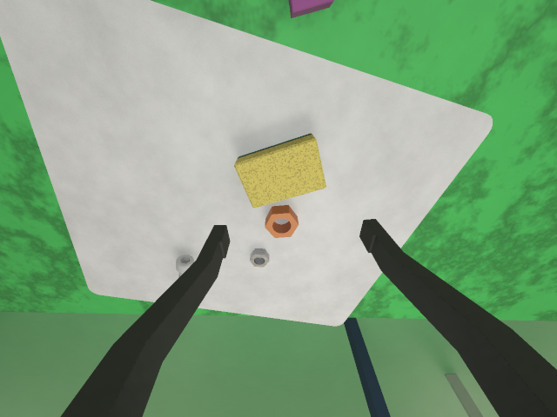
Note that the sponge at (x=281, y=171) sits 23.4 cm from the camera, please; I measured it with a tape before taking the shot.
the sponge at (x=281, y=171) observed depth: 23.4 cm
